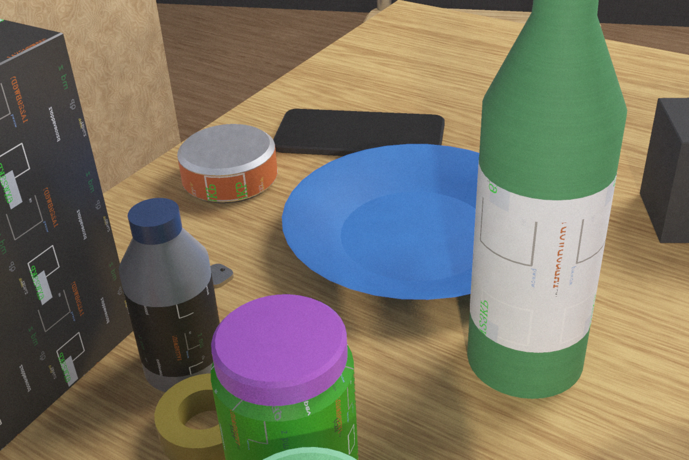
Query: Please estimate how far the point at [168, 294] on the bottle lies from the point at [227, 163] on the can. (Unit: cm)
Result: Going straight from the point at [168, 294] on the bottle to the point at [227, 163] on the can covers 23.2 centimetres.
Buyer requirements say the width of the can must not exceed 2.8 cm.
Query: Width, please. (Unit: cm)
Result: The physical width of the can comes out to 8.3 centimetres.
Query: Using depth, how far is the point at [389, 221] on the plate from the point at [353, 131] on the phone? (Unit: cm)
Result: Between the point at [389, 221] on the plate and the point at [353, 131] on the phone, the distance is 14.6 centimetres.
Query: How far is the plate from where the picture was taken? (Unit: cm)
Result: The plate has a depth from the camera of 69 centimetres.
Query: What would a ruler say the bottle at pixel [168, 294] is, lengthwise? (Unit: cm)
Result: The longest visible dimension of the bottle at pixel [168, 294] is 11.8 centimetres.
